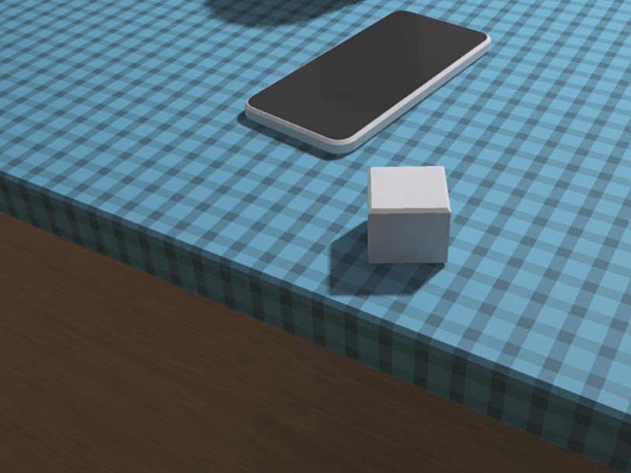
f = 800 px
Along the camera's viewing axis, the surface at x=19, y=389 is 45.9 in out.
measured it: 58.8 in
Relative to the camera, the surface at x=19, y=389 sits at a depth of 58.8 in.
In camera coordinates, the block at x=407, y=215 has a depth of 15.6 in.
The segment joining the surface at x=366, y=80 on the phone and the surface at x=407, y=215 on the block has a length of 7.2 in.
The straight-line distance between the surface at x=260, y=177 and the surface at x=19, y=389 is 46.3 in.
